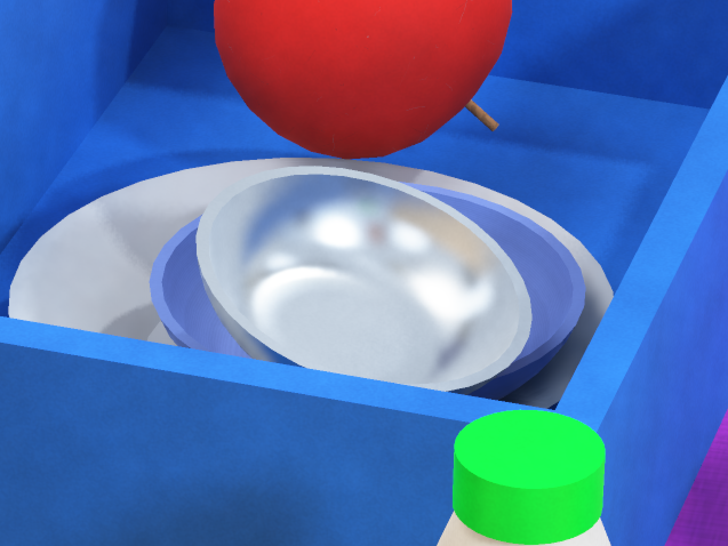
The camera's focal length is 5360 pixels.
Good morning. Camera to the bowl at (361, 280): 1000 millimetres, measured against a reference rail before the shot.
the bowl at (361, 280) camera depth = 1000 millimetres
